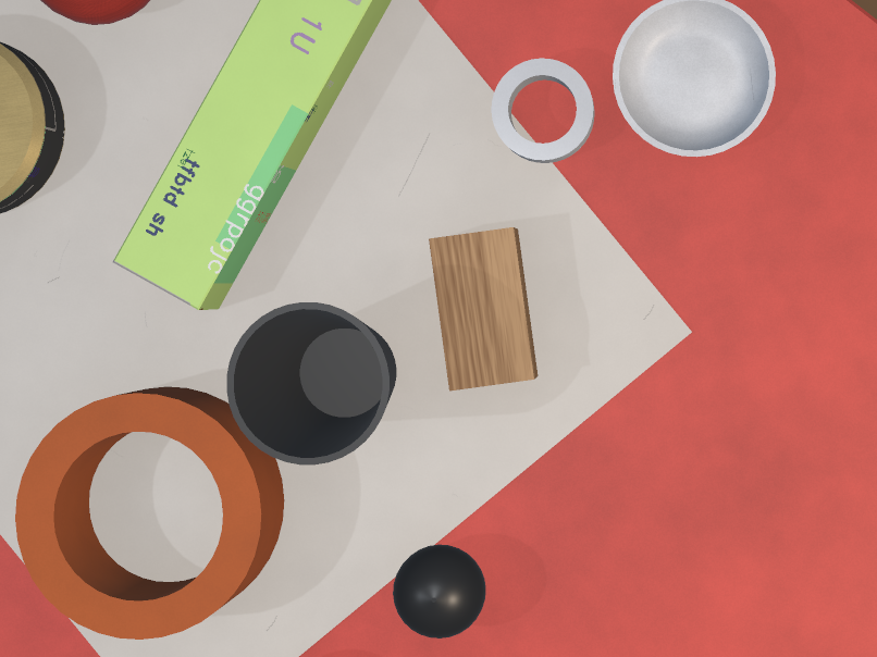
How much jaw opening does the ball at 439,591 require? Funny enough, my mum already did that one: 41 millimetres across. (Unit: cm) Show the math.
Real span ≈ 4.1 cm (from the question)
Answer: 4.1 cm
